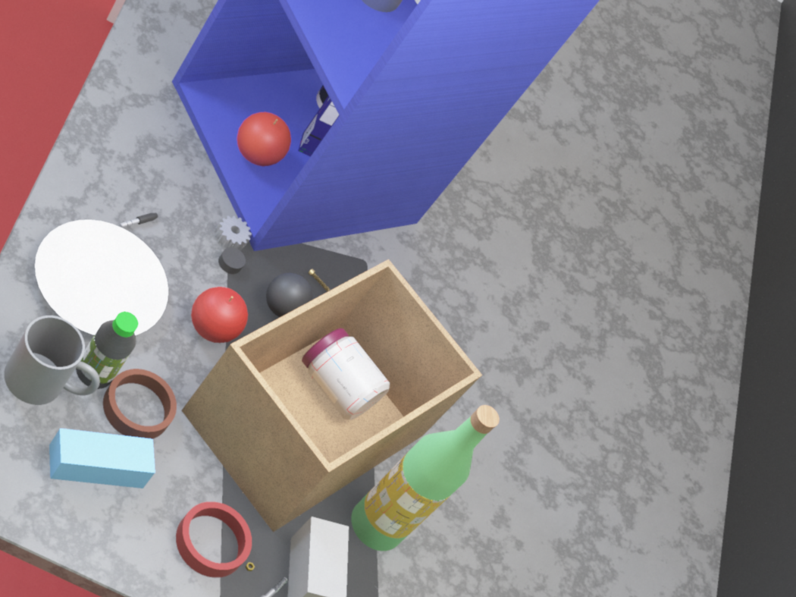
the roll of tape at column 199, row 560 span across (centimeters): 9
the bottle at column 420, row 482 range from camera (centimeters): 220
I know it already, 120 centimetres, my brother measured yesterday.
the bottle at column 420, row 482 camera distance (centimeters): 120
